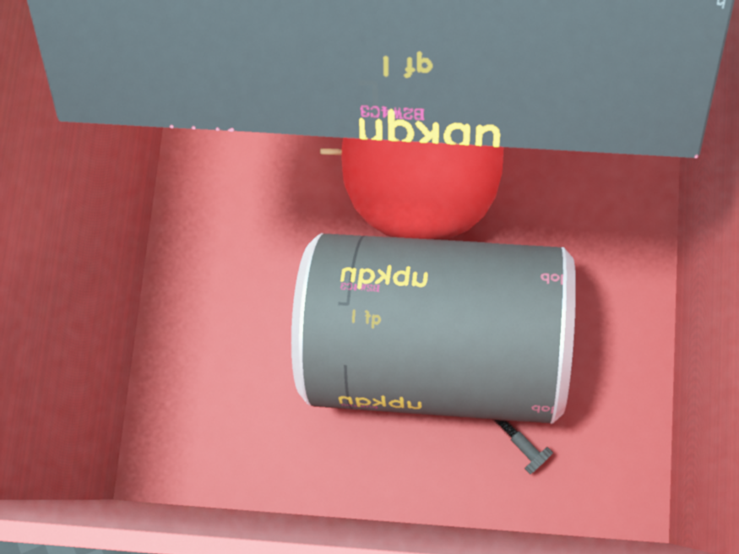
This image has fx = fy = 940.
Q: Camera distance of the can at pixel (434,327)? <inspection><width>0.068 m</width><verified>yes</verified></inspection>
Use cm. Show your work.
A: True size = 6.8 cm (your figure)
Edges: (427, 414), (438, 239)
Apparent size = √((438 - 427)² + (414 - 239)²) = 175 px
Distance from the camera = focal length · true size / apparent size = 940 · 6.8 / 175 = 36.5 cm
